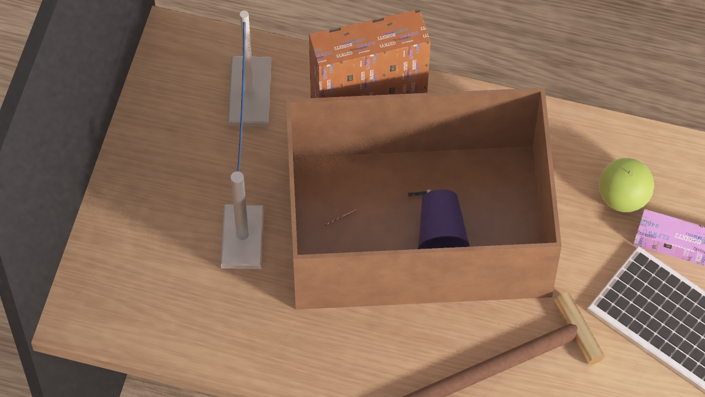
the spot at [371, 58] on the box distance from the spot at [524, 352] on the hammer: 0.48 m
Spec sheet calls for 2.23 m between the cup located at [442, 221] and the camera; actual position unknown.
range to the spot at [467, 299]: 3.39 m
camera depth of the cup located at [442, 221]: 3.37 m
